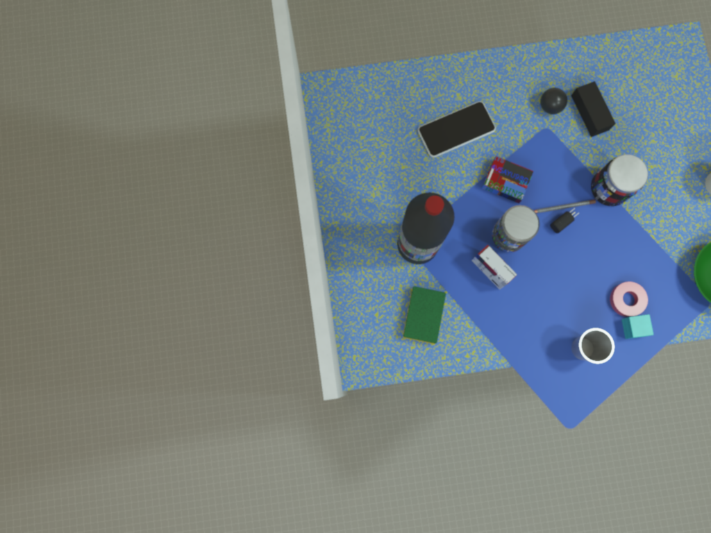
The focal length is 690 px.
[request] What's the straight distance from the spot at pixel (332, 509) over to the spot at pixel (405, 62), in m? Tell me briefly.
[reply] Just about 1.43 metres.
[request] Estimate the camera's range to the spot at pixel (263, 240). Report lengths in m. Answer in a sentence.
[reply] The depth is 2.38 metres.
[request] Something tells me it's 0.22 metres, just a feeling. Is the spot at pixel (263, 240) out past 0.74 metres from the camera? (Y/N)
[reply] Y.
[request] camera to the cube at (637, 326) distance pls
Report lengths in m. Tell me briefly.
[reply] Close to 1.37 metres.
